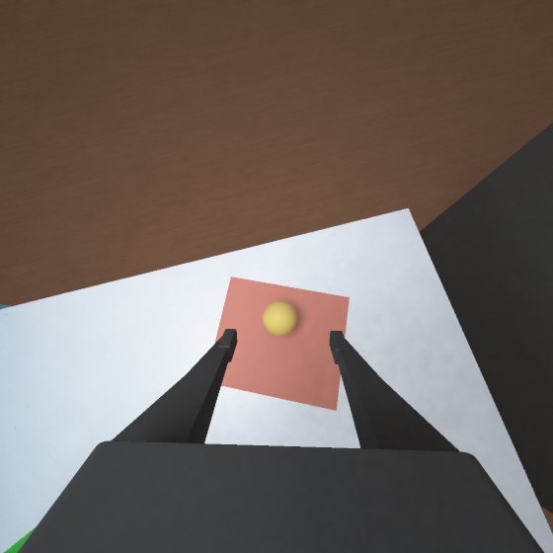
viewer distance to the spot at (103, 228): 158.2 centimeters.
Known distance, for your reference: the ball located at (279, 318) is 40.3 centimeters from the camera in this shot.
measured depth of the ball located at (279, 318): 40.3 centimeters.
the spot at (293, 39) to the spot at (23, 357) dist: 242.2 centimeters.
